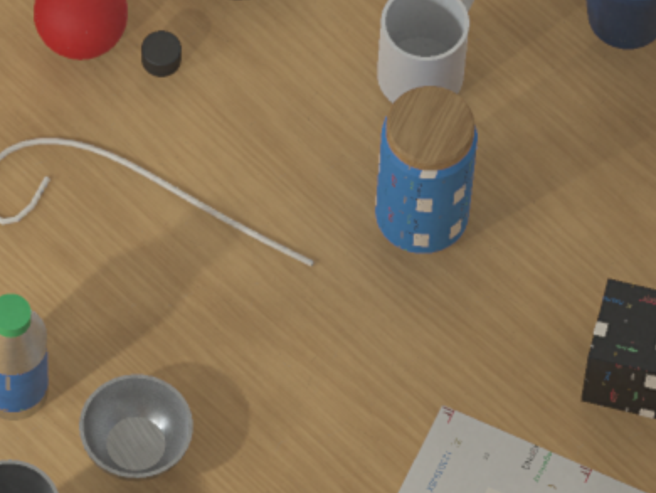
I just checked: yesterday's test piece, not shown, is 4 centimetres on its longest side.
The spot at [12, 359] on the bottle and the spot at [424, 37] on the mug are 46 centimetres apart.
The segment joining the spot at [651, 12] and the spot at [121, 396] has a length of 51 centimetres.
